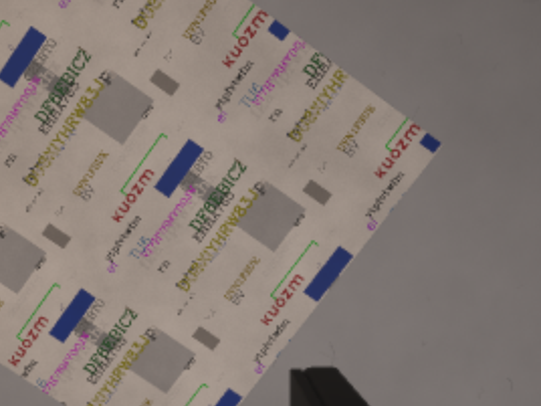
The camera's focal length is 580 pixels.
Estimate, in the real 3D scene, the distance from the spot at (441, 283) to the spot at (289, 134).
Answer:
10.5 cm
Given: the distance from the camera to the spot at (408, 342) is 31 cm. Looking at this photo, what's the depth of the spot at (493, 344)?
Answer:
31.9 cm
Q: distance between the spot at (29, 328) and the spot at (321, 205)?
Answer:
15.2 cm
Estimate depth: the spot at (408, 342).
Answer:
31 cm
